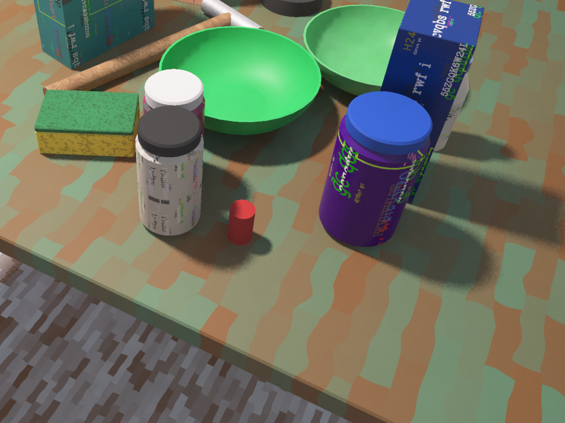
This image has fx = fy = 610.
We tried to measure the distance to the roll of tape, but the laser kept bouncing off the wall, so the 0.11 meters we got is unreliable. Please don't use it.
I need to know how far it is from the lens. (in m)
Maybe 0.903 meters.

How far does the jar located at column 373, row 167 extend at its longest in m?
Estimated 0.152 meters.

